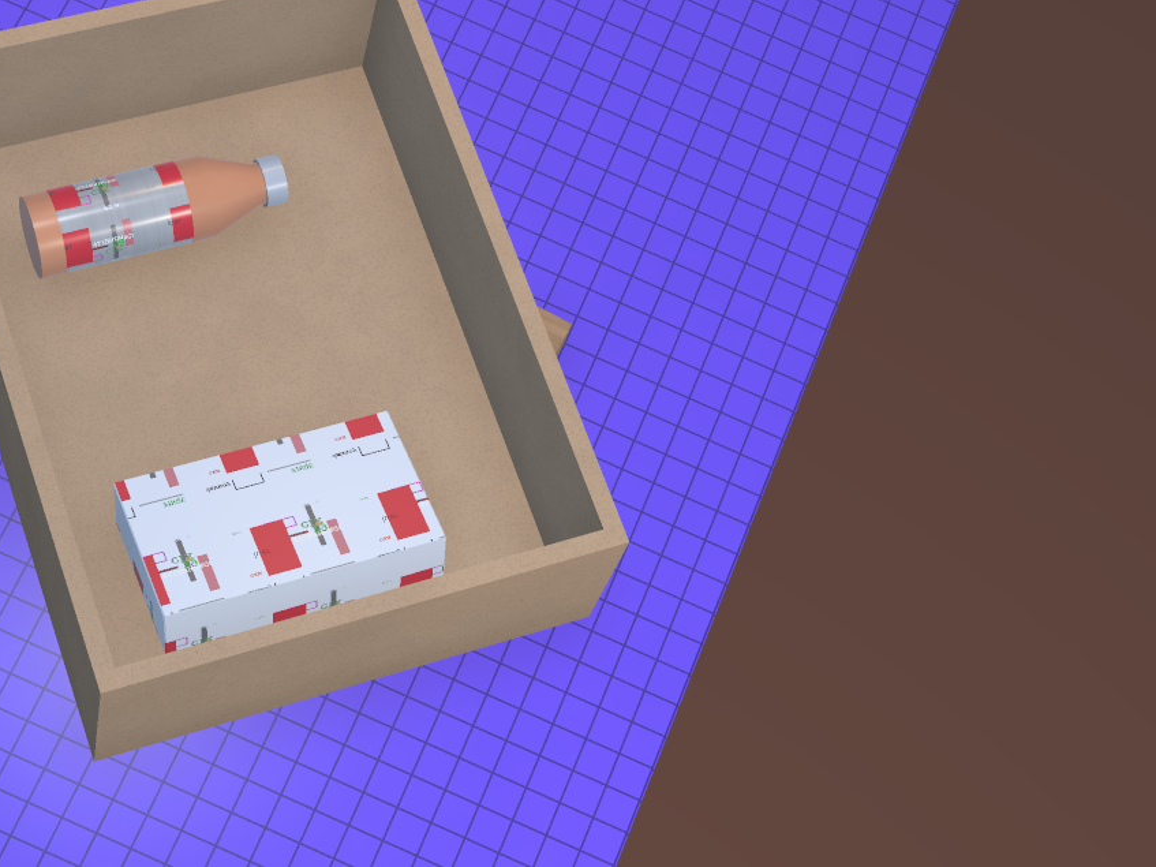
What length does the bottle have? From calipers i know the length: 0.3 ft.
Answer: 0.3 ft
